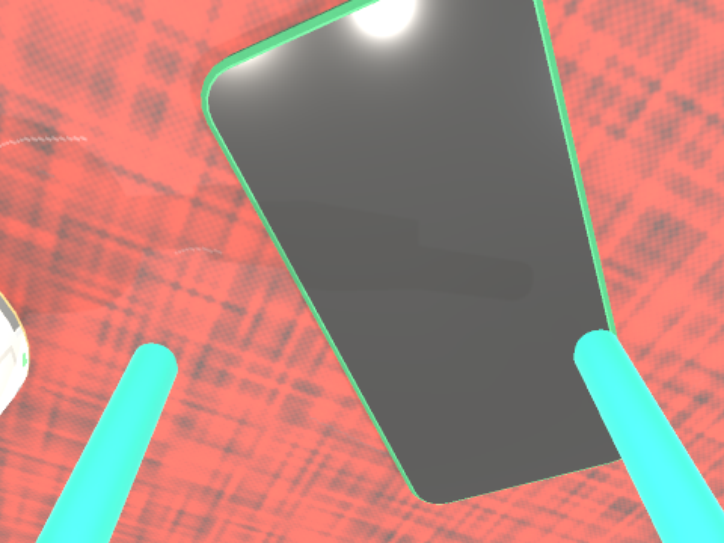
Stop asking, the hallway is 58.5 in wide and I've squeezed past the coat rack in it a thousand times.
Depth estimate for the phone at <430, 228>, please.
5.3 in

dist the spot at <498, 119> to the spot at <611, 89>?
1.1 in

